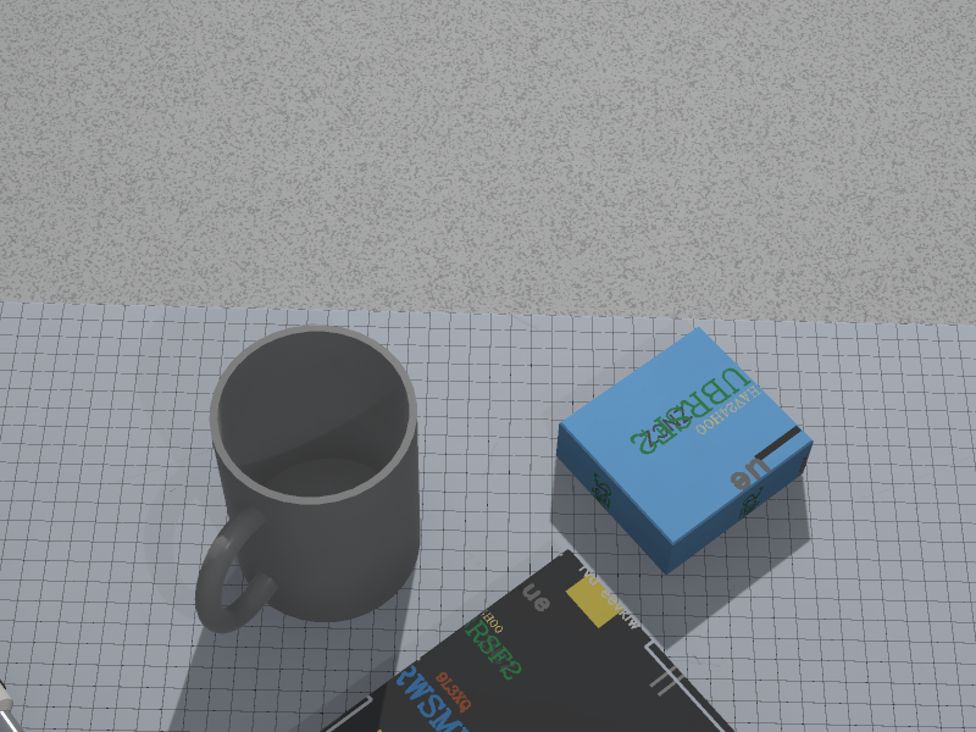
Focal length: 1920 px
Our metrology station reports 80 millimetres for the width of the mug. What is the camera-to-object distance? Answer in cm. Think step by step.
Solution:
Actual size ≈ 8.0 cm (given)
Endpoints: (221, 479), (417, 479)
Size in the image = 417 - 221 = 196 px
Depth = focal length * actual size / size in the image = 1920 * 8.0 / 196 = 78.4 cm
